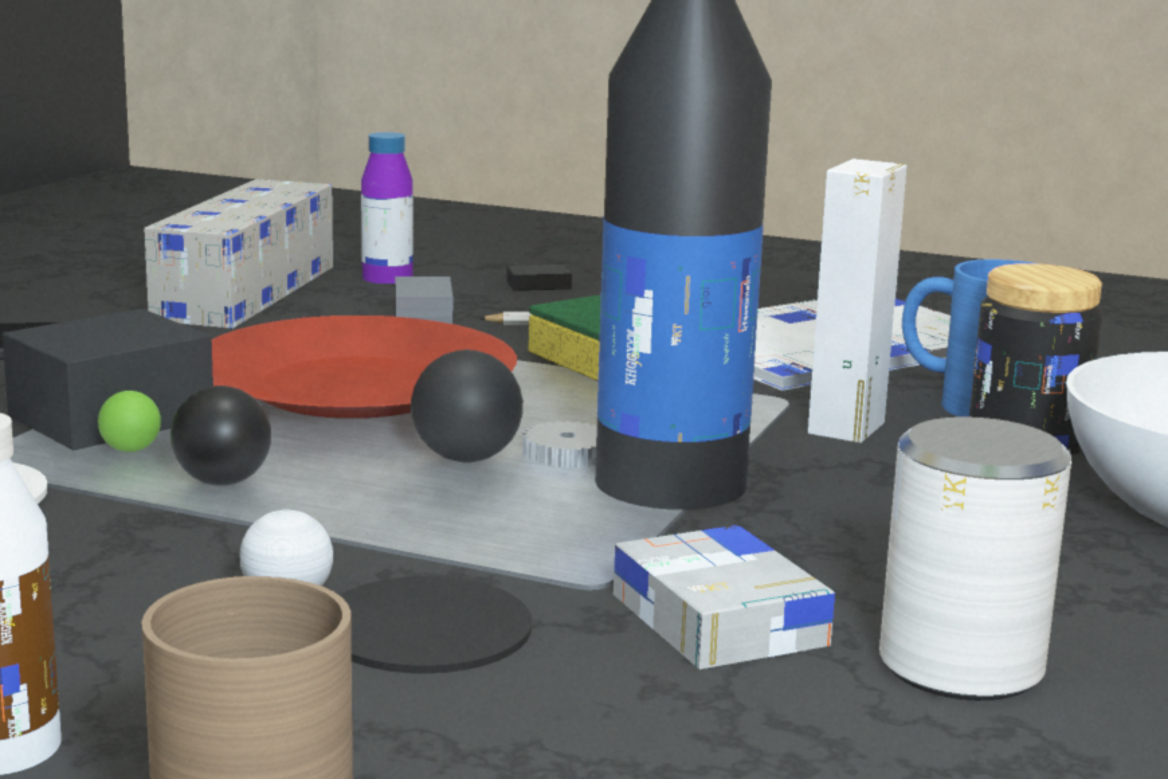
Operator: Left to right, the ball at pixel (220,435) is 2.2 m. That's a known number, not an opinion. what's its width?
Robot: 2.2 m can't be right. It looks like about 2.2 inches.
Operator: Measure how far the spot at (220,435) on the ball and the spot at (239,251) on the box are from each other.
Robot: 15.1 inches.
